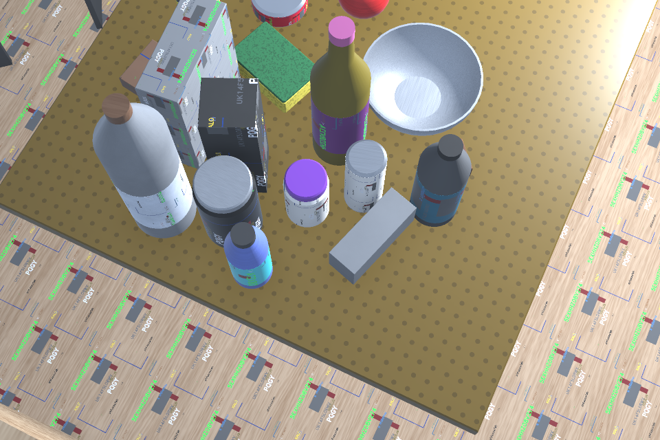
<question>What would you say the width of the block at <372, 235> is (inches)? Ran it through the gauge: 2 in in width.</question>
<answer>2 in</answer>
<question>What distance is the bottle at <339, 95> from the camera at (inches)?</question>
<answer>It's 43.1 in away.</answer>
